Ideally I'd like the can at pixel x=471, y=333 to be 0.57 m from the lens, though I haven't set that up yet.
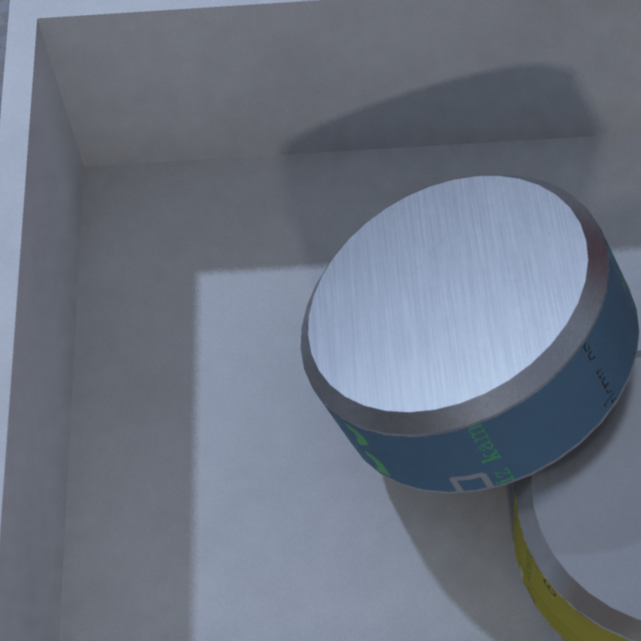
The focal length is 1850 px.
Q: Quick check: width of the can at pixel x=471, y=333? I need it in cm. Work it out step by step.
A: Depth ≈ 47.0 cm
Edge pixels: (337, 423), (607, 244)
Size in pixels = sqrt((607 - 337)^2 + (423 - 244)^2) = 324 px
Actual size = depth * size in pixels / focal length = 47.0 * 324 / 1850 = 8.2 cm
